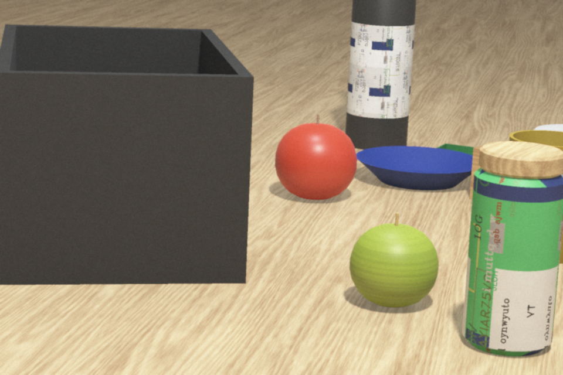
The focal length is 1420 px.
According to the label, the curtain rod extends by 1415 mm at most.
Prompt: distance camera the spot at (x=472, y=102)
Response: Somewhere near 2077 mm.

